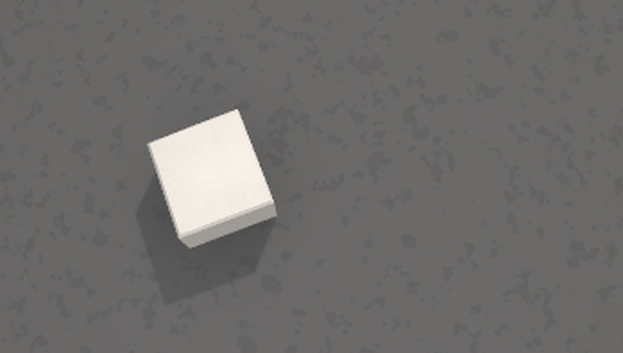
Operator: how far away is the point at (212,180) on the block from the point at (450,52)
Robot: 11.6 centimeters
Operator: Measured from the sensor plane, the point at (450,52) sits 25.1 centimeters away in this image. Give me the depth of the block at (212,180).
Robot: 21.2 centimeters
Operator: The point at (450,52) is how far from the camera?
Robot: 25.1 centimeters
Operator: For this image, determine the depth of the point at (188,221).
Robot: 20.8 centimeters
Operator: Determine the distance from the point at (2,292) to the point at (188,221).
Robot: 9 centimeters
